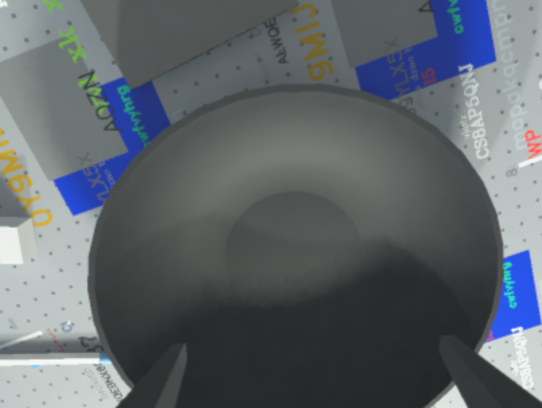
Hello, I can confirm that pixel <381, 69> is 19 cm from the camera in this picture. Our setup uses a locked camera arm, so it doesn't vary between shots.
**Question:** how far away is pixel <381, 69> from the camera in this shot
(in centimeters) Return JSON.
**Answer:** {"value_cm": 19}

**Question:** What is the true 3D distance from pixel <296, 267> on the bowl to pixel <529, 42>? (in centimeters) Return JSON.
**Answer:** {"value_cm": 14.4}

